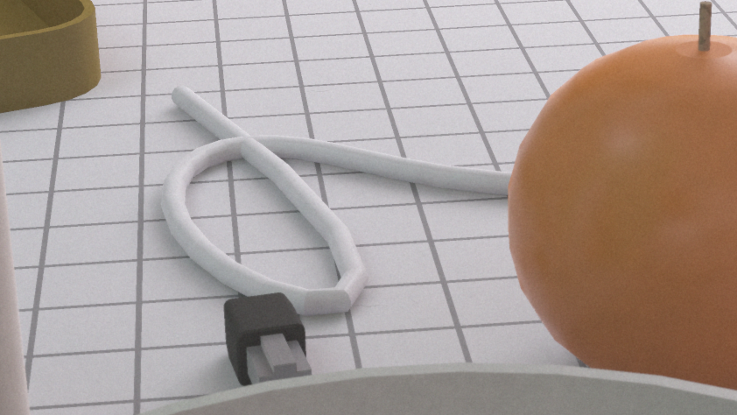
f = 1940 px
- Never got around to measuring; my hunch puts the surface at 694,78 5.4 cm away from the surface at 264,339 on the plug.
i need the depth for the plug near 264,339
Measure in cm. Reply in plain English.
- The range from the camera to the plug near 264,339 is 43 cm.
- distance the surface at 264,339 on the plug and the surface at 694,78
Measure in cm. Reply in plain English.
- The 3D distance between the surface at 264,339 on the plug and the surface at 694,78 comes to 11.1 cm.
